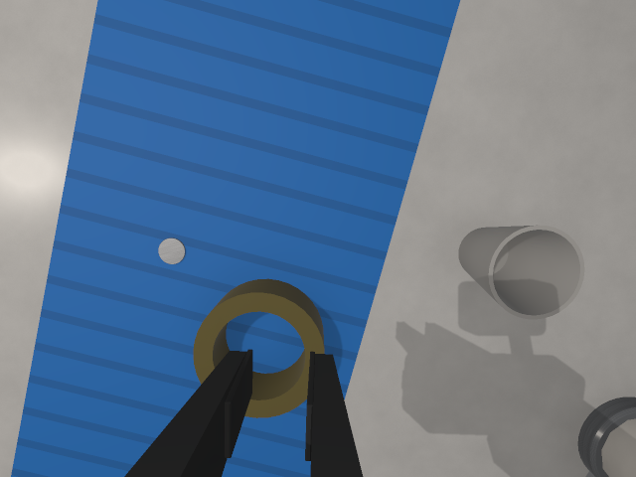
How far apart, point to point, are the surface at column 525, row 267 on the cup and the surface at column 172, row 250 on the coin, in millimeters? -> roughly 308 millimeters
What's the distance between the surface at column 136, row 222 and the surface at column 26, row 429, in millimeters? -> roughly 234 millimeters
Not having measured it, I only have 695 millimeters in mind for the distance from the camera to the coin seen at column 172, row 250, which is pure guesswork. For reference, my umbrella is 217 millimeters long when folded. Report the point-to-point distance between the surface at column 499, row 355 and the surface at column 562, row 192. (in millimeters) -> roughly 161 millimeters
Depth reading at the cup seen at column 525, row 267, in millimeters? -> roughly 332 millimeters
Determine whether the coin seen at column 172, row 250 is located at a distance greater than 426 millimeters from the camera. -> no
